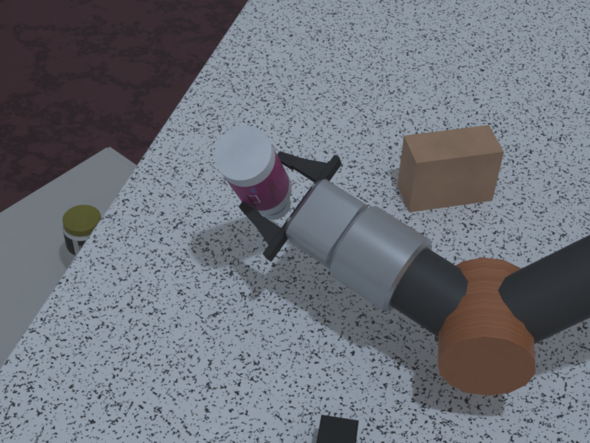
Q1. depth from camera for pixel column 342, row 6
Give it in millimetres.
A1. About 1181 mm from the camera.

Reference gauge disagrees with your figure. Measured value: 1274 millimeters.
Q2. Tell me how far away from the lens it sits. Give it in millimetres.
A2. 1274 mm.

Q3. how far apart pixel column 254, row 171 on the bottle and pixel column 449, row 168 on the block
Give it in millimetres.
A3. 259 mm

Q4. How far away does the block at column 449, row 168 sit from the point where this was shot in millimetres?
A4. Depth: 962 mm.

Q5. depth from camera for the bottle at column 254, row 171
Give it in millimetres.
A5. 789 mm.

